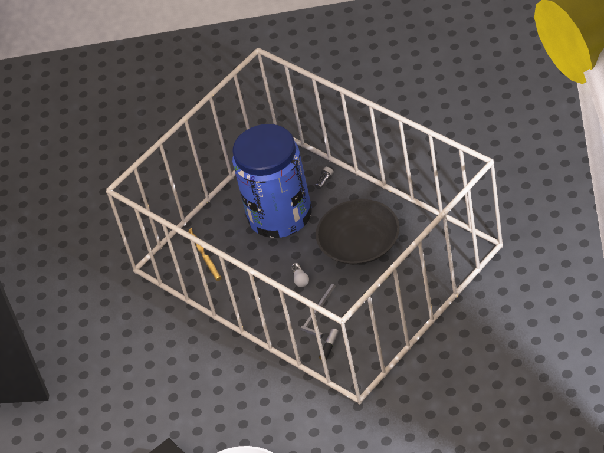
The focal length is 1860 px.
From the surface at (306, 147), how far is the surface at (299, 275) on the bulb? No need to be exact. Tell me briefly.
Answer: Looks like 0.2 m.
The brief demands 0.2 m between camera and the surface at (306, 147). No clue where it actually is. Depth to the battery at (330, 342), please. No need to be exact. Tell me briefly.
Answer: I'd estimate 2.3 m.
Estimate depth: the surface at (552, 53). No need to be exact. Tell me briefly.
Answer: 1.6 m, roughly.
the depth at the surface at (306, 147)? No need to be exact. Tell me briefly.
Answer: Maybe 2.5 m.
